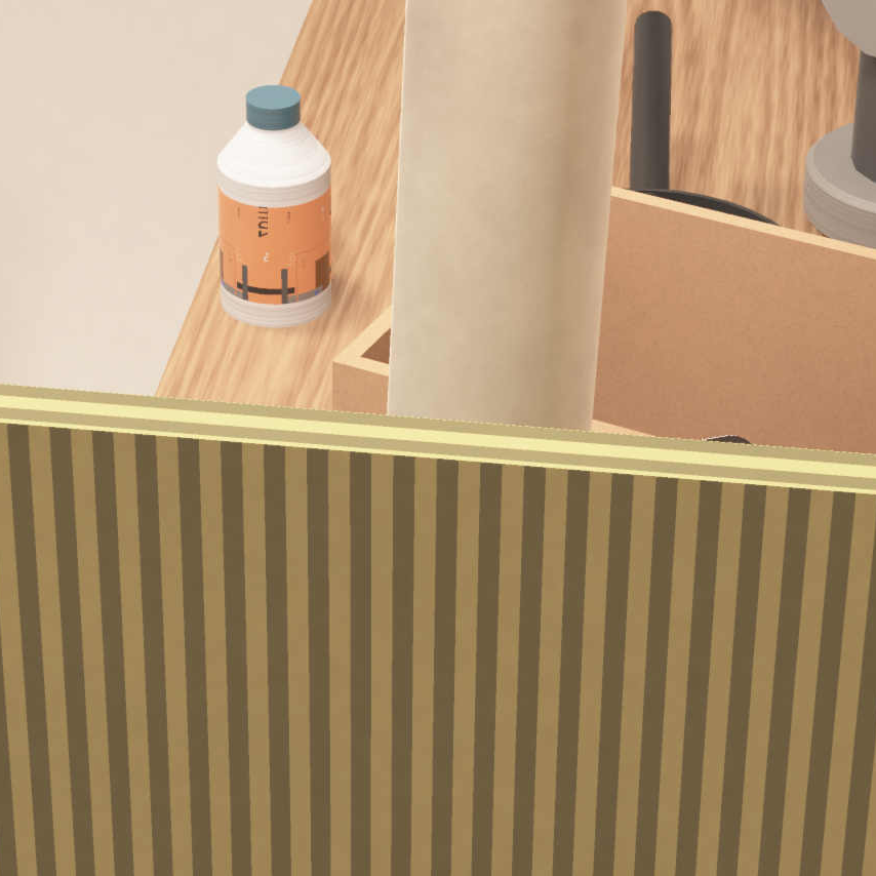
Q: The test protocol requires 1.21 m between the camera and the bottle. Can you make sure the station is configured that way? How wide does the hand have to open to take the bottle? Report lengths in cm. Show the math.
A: Distance ≈ 183.2 cm
Edge pixels: (218, 206), (330, 206)
Apparent size = 330 − 218 = 112 px
Focal length ≈ 3310 px
True size = distance × apparent size ÷ focal length = 183.2 × 112 ÷ 3310 = 6.2 cm
